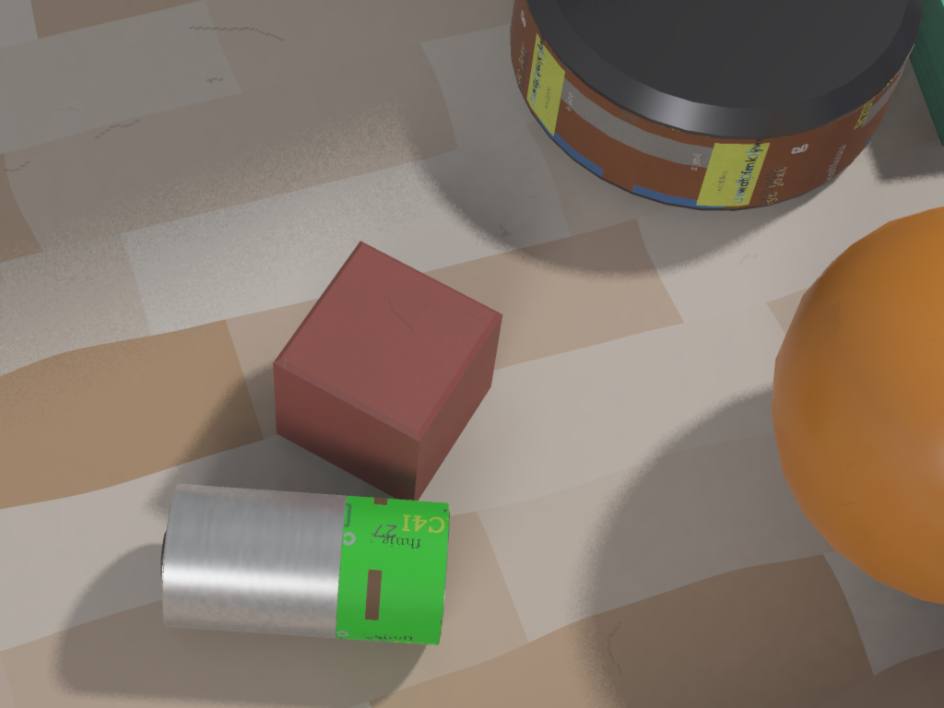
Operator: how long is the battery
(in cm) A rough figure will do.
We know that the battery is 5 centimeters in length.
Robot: 5 centimeters
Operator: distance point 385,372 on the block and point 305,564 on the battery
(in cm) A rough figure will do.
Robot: 4 centimeters
